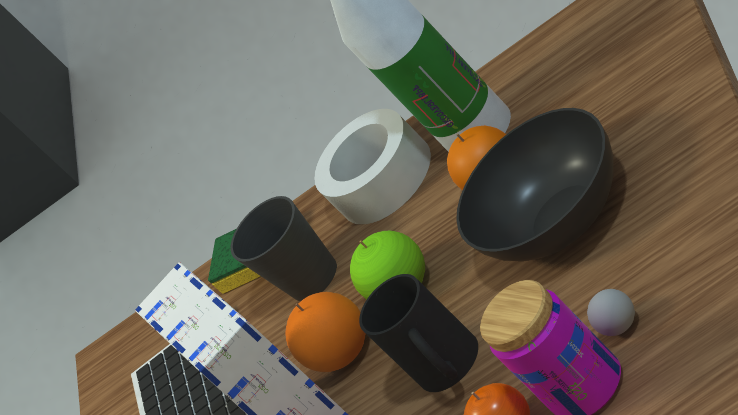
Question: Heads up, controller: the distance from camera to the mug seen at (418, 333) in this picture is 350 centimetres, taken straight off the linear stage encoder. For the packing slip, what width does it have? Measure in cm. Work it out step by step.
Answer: Distance ≈ 350.0 cm (from the question)
Endpoints: (393, 359), (444, 307)
Span in pixels = sqrt((444 - 393)^2 + (359 - 307)^2) = 73 px
Focal length ≈ 2900 px
Actual span = distance * span in pixels / focal length = 350.0 * 73 / 2900 = 8.8 cm
